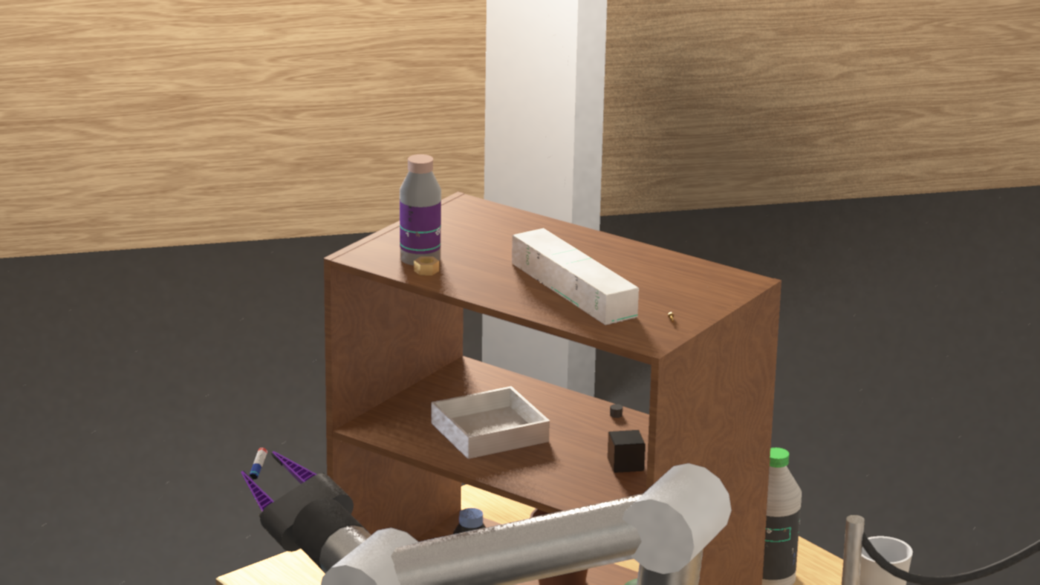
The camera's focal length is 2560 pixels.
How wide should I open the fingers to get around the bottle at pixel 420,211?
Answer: Approximately 0.05 meters.
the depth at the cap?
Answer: Approximately 3.22 meters.
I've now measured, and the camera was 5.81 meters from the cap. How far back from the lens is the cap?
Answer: 5.81 meters.
